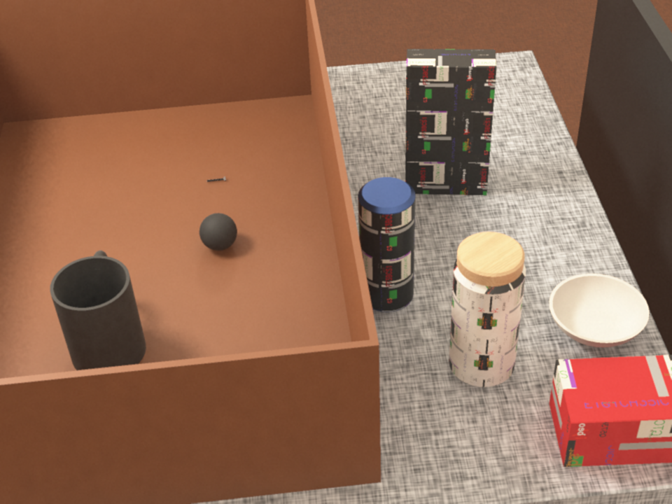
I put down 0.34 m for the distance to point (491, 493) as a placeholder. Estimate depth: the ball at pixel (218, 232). approx. 1.057 m
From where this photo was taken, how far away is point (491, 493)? approx. 0.85 m
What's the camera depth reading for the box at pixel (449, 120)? approx. 1.076 m
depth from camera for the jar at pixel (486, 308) approx. 0.86 m
